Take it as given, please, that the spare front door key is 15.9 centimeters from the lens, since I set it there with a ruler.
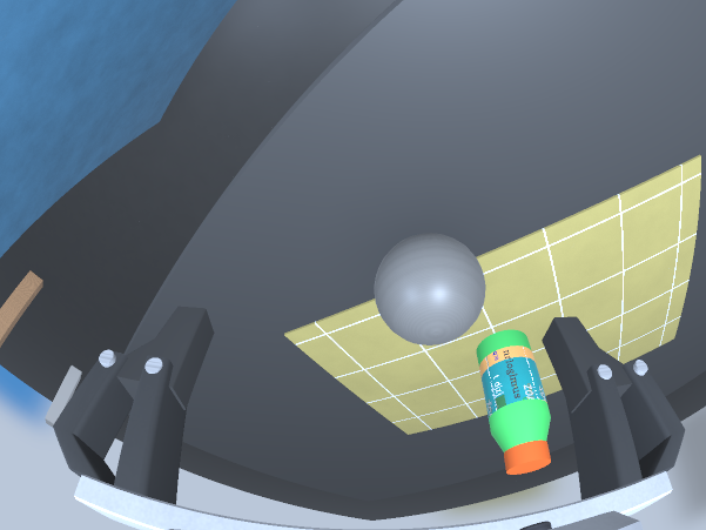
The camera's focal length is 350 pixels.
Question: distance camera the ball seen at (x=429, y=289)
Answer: 14.6 centimeters

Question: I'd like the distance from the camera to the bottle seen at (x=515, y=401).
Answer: 19.3 centimeters

